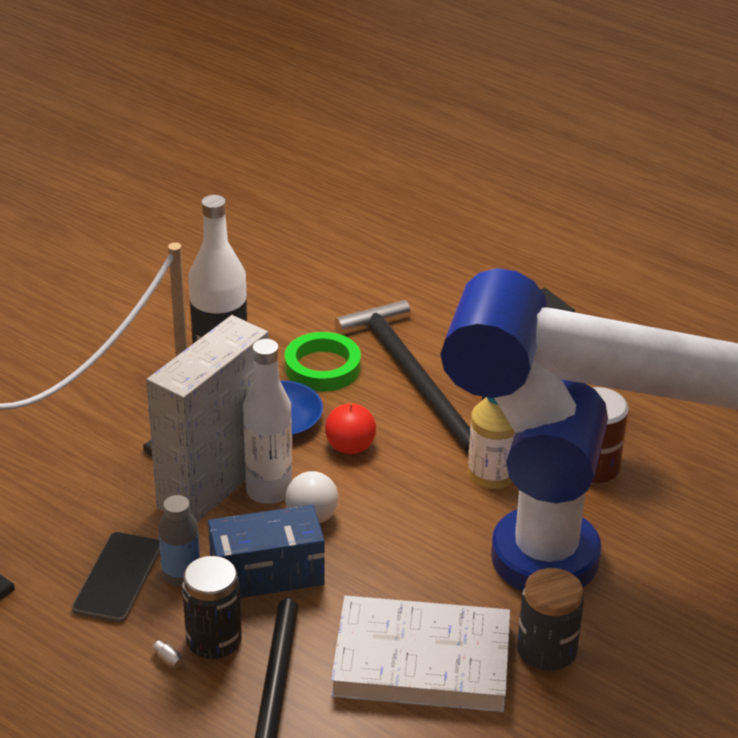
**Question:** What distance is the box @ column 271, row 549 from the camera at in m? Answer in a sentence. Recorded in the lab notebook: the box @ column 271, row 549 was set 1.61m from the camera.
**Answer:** The distance between the lens and the box @ column 271, row 549 is 1.61m.

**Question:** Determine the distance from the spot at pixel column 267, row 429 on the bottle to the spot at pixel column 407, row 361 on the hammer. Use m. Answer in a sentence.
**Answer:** A straight line from the spot at pixel column 267, row 429 on the bottle to the spot at pixel column 407, row 361 on the hammer would be 0.27m long.

